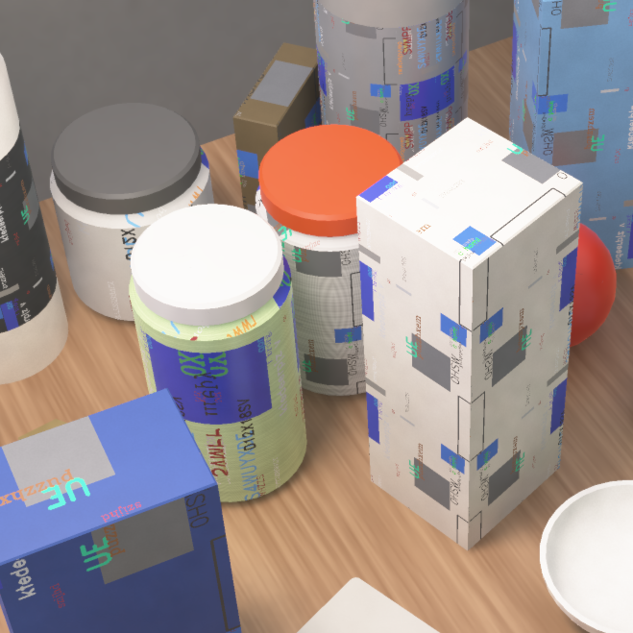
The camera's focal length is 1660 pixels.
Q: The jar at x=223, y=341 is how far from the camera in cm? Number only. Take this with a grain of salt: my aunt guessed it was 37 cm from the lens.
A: 78.2
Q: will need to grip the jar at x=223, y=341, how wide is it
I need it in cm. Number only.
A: 7.6
